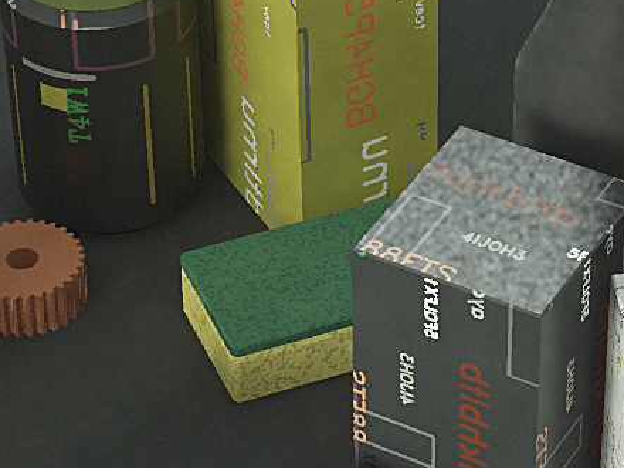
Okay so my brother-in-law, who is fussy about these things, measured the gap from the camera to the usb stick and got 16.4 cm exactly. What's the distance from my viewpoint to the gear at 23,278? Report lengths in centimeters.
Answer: Around 122.8 cm.
